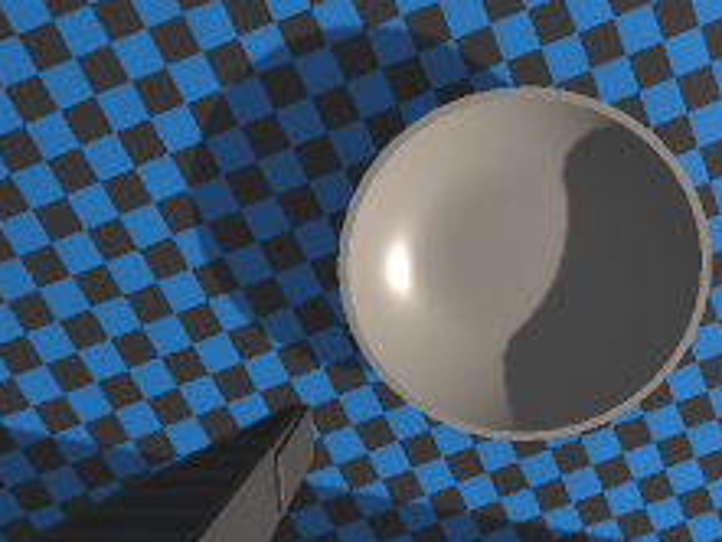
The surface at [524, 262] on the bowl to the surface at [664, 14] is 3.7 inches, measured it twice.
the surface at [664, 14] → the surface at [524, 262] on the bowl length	3.7 inches
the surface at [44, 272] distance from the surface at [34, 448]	2.7 inches
